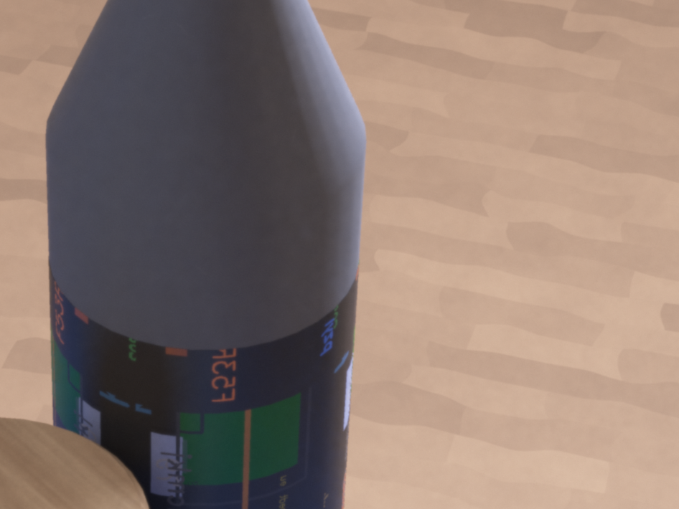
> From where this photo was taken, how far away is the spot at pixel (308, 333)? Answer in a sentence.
It's about 0.623 metres away.
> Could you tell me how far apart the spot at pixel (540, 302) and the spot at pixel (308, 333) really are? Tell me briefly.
Approximately 1.539 metres.
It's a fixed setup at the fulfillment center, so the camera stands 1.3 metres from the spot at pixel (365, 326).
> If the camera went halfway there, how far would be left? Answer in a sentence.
It works out to 0.65 metres.
